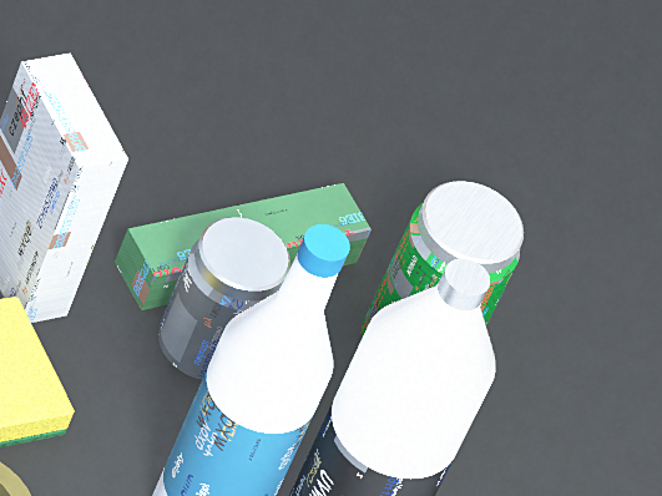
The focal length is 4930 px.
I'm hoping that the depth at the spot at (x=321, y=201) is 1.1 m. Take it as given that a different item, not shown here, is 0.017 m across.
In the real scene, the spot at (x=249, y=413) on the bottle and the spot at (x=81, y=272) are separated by 0.24 m, point to point.
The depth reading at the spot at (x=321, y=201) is 3.51 m.
